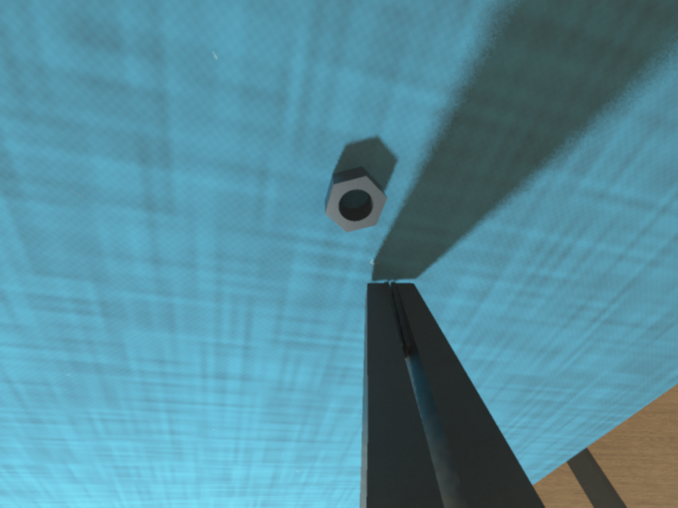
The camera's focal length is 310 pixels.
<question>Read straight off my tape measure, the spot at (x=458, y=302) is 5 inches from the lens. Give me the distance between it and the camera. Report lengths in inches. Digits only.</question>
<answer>5</answer>
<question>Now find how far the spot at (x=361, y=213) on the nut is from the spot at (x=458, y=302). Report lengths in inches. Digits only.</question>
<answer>2.4</answer>
